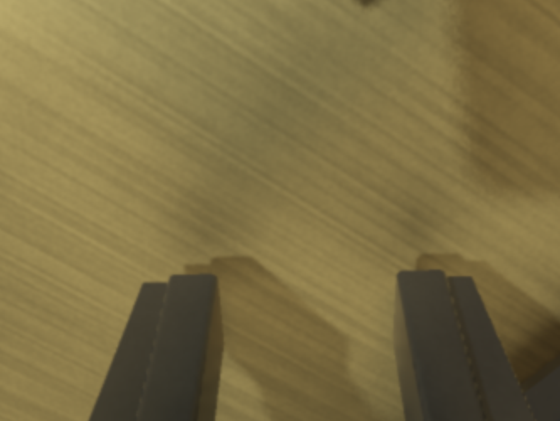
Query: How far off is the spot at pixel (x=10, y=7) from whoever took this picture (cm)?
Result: 8.7 centimetres
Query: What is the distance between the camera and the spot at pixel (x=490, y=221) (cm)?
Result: 10 centimetres
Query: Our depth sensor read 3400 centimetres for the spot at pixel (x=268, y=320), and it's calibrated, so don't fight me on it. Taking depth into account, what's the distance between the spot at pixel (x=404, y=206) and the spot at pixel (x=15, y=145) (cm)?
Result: 5.2 centimetres
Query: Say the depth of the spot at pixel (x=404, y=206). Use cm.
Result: 9.9 centimetres
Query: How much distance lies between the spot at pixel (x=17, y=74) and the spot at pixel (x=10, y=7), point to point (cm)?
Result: 0.9 centimetres
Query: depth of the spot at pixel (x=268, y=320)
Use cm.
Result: I think there's been a mix-up: it looks like 11.1 centimetres, not 3400 centimetres.
